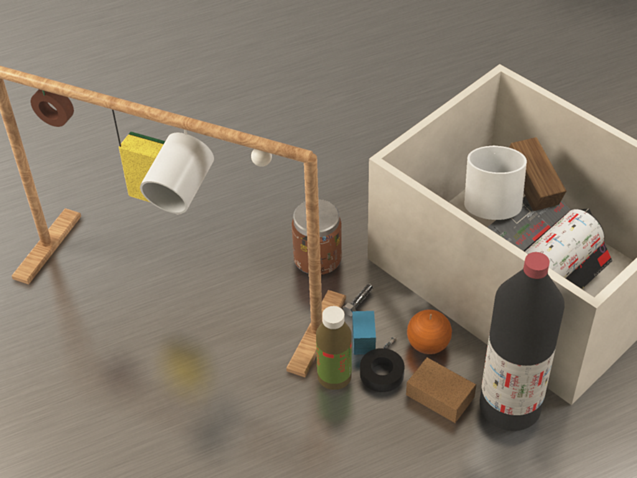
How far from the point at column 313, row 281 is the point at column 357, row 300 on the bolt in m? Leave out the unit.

0.15

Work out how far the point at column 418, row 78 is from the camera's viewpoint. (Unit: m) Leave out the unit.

2.07

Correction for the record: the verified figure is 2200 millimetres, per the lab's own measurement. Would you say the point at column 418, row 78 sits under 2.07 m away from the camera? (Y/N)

N

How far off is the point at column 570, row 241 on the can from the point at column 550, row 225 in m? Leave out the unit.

0.13

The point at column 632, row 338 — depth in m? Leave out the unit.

1.73

